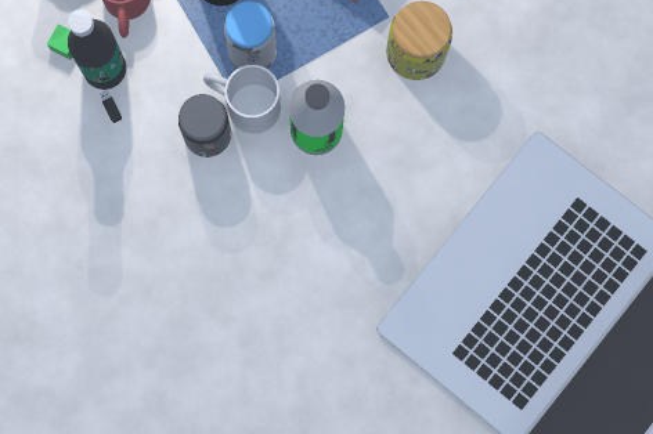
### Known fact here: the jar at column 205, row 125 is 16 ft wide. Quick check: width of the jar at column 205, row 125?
Roughly 0.2 ft. The 16 ft figure must have the wrong number or unit.

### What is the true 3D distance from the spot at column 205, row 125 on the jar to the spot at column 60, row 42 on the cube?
0.8 ft

